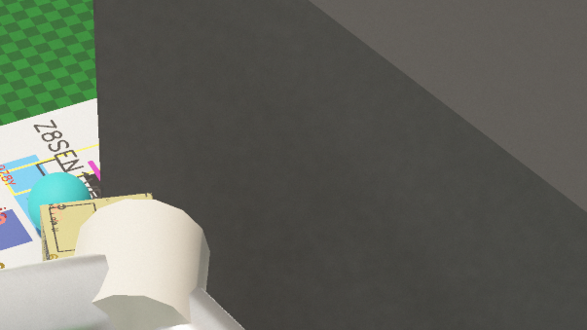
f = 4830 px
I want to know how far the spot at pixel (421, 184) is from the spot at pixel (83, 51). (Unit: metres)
~1.72 m
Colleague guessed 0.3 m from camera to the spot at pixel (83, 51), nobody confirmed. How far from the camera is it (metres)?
~4.5 m
